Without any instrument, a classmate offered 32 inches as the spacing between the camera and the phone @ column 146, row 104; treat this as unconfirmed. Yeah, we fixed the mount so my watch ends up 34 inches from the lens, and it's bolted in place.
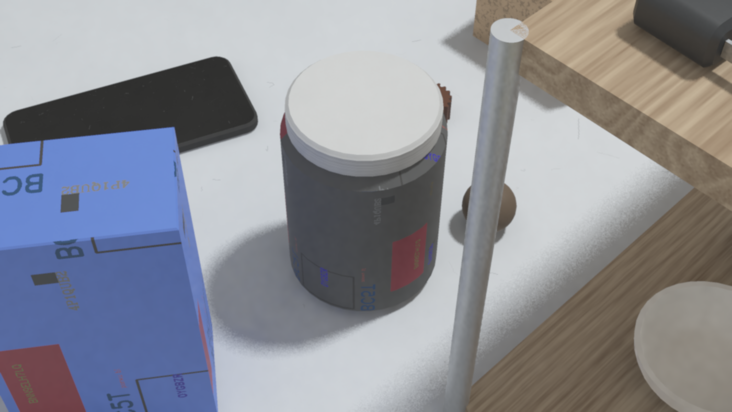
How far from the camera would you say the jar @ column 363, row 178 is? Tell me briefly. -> That's 19.4 inches.
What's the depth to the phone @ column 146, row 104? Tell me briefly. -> It's 26.5 inches away.
